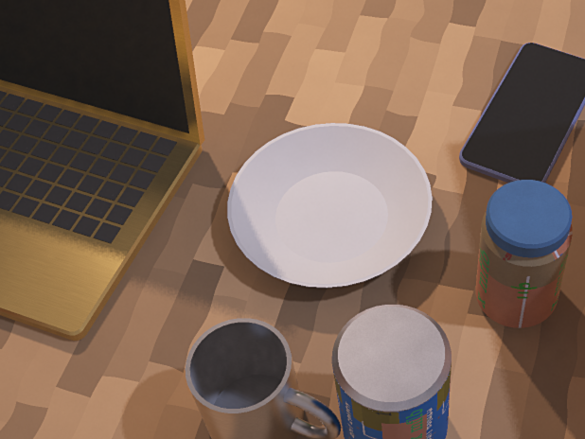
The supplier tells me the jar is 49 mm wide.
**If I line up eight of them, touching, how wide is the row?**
392 mm

